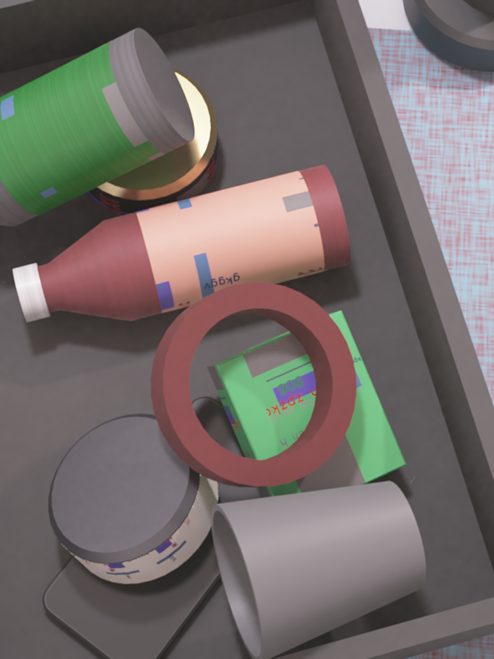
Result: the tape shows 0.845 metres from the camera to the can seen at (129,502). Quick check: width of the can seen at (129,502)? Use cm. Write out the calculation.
Distance from the camera = 84.5 cm (your figure)
Edges: (75, 444), (185, 562)
Apparent size = sqrt((185 - 75)^2 + (562 - 444)^2) = 161 px
Focal length ≈ 1530 px
Physical size = distance from the camera * apparent size / focal length = 84.5 * 161 / 1530 = 8.9 cm
